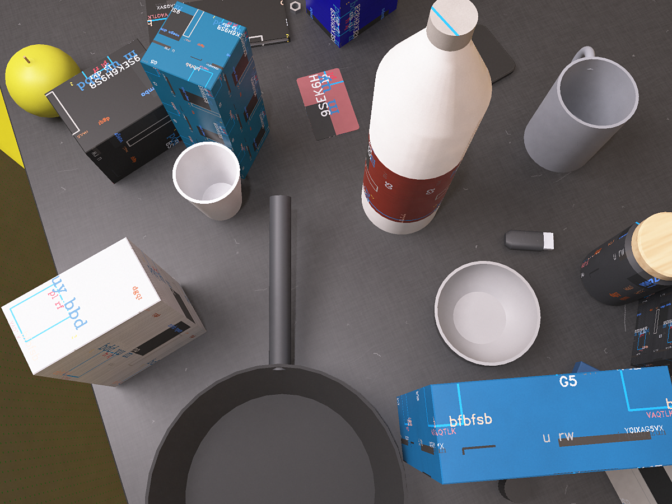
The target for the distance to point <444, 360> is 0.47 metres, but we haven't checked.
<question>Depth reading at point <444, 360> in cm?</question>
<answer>61.2 cm</answer>
